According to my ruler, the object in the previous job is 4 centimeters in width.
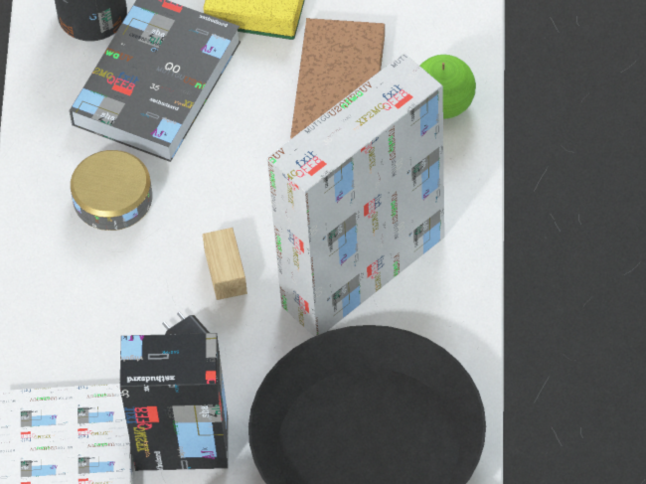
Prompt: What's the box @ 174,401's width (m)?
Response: 0.1

